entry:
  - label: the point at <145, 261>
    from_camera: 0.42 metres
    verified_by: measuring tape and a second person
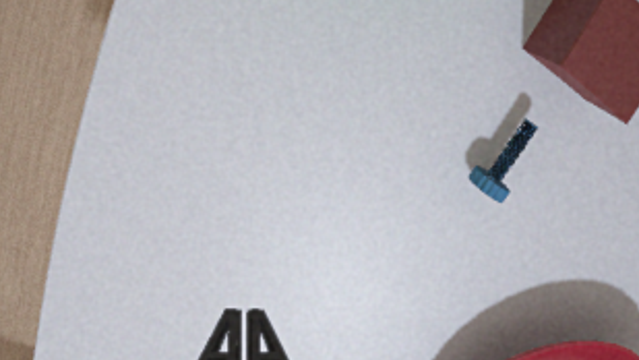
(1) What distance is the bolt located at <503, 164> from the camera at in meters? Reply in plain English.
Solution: The scene depth at the bolt located at <503, 164> is 0.36 metres.
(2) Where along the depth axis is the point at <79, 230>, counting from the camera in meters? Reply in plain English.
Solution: Along the camera's viewing axis, the point at <79, 230> is 0.41 metres out.
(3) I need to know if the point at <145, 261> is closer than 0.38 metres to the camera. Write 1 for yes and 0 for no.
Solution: 0
